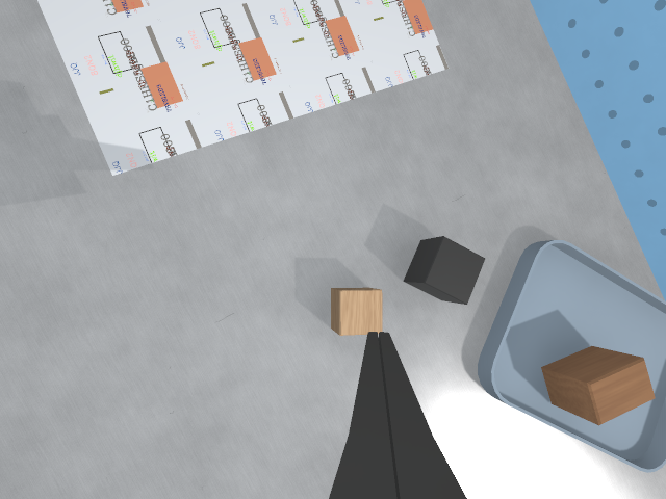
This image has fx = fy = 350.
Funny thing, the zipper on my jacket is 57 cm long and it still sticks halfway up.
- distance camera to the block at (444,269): 26.4 cm.
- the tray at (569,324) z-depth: 32.8 cm.
